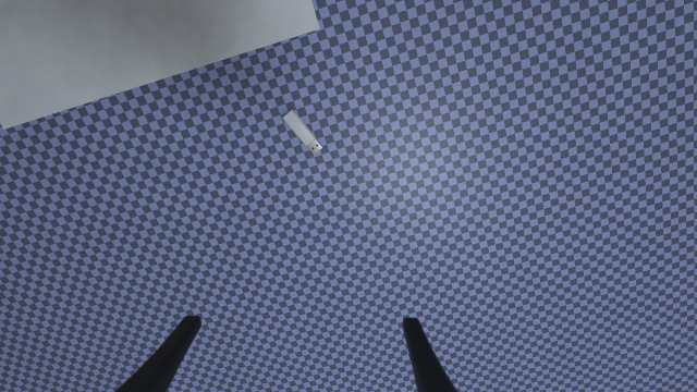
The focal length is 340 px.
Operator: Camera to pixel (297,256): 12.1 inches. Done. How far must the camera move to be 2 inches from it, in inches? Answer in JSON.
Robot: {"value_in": 10.1}
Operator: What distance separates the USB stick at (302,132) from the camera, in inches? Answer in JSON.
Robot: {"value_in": 10.5}
